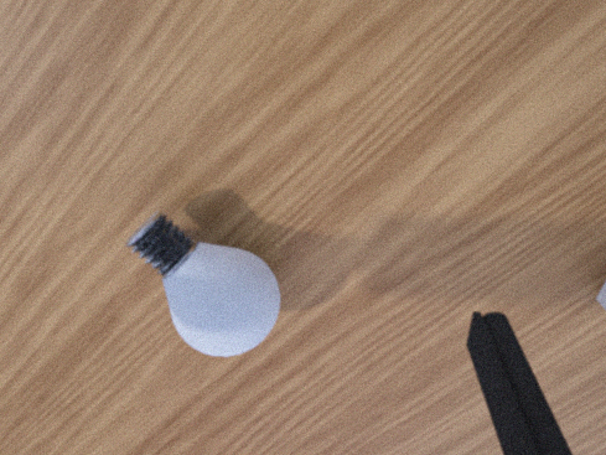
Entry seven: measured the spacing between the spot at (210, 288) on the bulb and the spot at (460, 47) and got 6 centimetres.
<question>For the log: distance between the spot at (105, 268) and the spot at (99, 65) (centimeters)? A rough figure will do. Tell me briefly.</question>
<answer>Straight line: 4 centimetres.</answer>
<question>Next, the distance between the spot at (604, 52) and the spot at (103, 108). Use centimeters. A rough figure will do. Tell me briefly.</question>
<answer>I get 9 centimetres.</answer>
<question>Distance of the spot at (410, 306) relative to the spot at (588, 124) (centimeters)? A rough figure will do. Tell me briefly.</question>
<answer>I get 5 centimetres.</answer>
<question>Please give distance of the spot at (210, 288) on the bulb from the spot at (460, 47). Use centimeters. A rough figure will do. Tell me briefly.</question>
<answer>Straight line: 6 centimetres.</answer>
